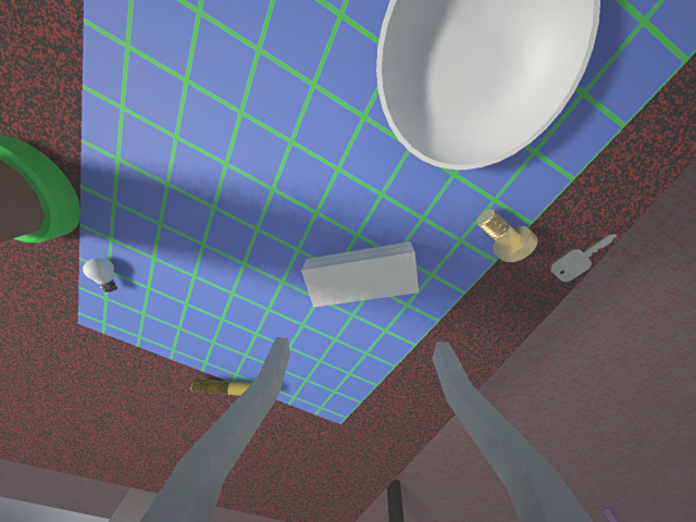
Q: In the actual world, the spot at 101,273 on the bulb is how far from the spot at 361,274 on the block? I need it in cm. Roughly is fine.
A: My estimate is 26 cm.
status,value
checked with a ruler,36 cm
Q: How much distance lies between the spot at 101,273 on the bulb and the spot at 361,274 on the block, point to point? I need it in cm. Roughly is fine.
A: Straight line: 36 cm.
